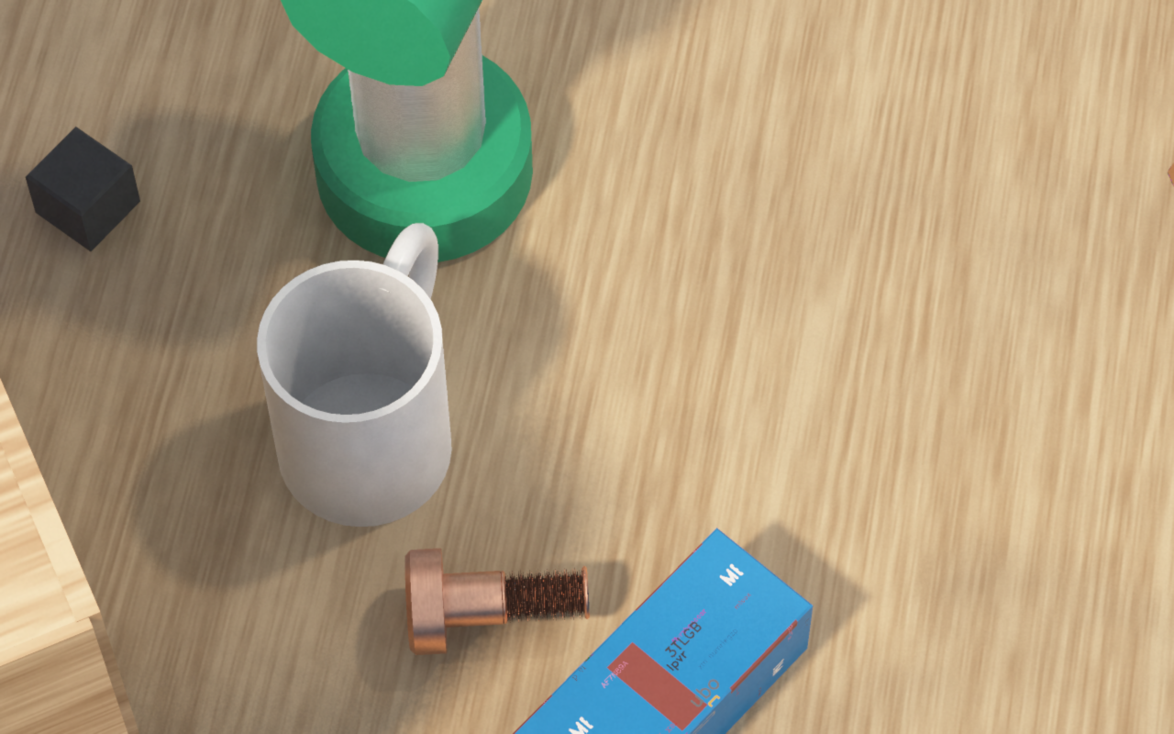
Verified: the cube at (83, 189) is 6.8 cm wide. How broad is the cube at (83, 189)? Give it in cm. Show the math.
Real span ≈ 6.8 cm, as given
So the width is 6.8 cm.
